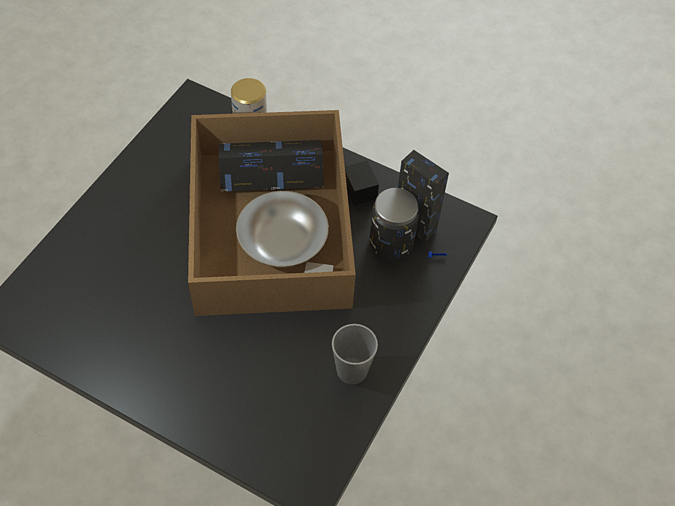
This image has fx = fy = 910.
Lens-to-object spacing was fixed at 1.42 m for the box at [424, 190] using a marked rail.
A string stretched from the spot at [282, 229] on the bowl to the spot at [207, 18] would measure 1.53 m.
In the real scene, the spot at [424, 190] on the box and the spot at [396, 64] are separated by 1.42 m, point to point.
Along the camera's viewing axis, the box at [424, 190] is 1.42 m out.
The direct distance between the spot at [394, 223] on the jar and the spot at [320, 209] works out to 0.15 m.
